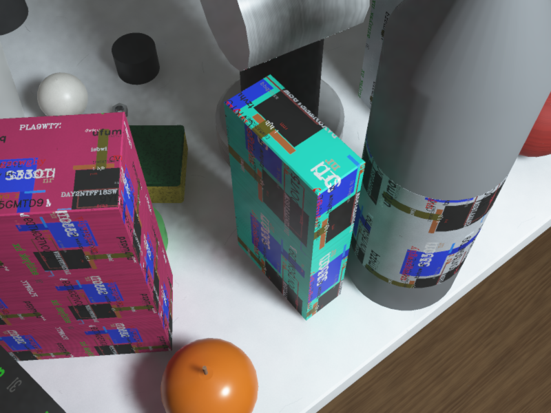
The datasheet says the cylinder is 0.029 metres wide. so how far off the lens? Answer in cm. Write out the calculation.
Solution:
True span ≈ 2.9 cm, as given
Edge pixels: (115, 63), (156, 53)
Span in the image = √((156 - 115)² + (63 - 53)²) = 42 px
Focal length ≈ 680 px
Distance = focal length × true span / span in the image = 680 × 2.9 / 42 = 47.0 cm
